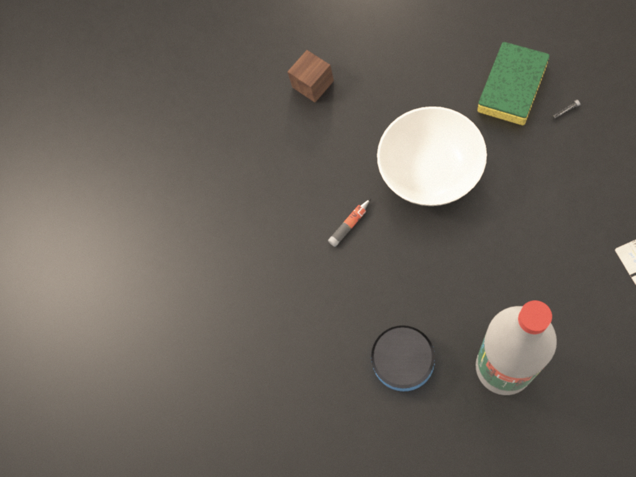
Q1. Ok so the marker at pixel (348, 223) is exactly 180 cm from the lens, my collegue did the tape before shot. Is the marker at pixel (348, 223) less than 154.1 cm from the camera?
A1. No.

